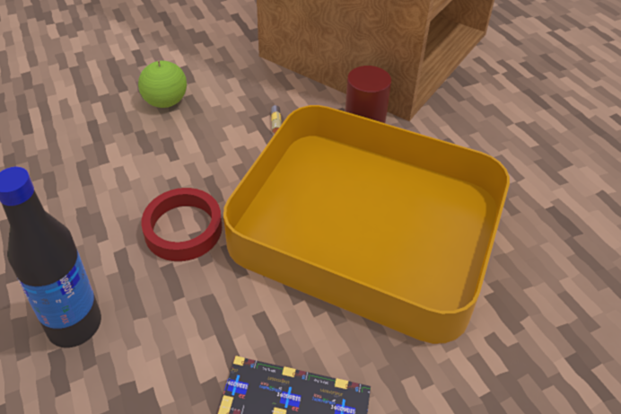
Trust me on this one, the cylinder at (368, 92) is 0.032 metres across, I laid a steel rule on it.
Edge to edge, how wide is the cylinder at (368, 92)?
0.032 metres wide.

